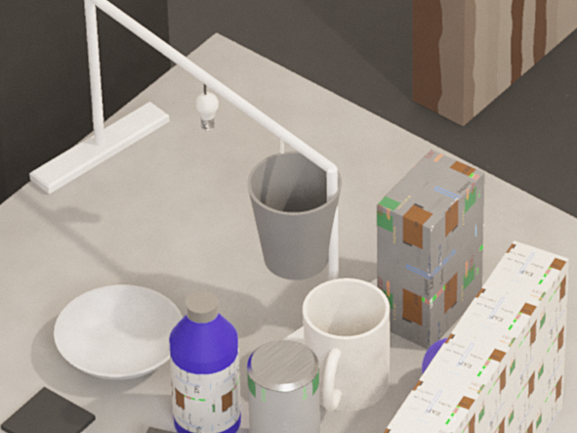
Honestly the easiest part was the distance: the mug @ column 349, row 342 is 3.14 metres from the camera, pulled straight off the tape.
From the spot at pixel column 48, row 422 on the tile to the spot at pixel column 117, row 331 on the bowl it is 0.12 metres.
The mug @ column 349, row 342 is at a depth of 3.14 metres.
